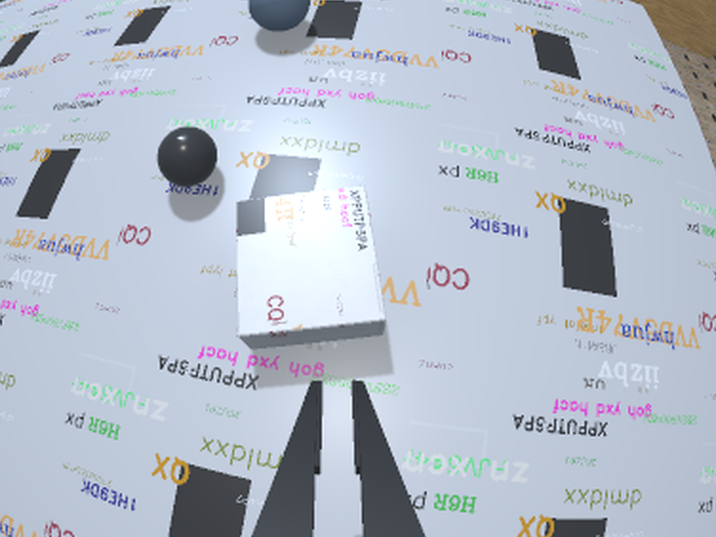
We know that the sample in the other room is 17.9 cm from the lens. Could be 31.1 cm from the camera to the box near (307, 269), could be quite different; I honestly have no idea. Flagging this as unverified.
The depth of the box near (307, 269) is 23.3 cm.
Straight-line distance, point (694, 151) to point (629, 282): 18.8 cm.
